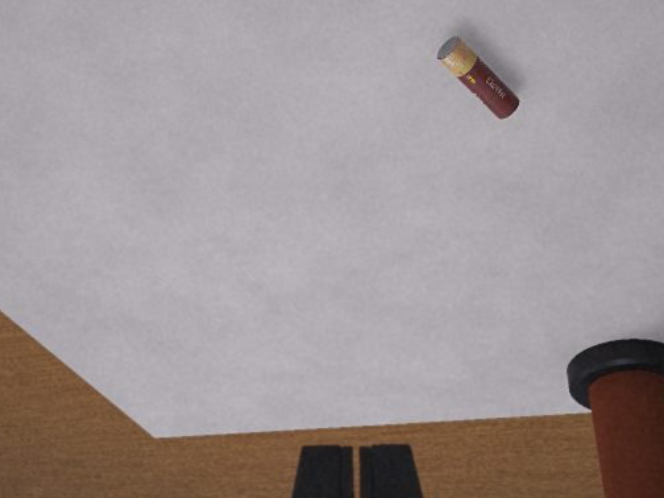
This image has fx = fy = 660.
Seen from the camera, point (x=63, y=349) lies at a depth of 61.8cm.
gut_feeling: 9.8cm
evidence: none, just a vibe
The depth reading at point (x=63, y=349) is 61.8cm.
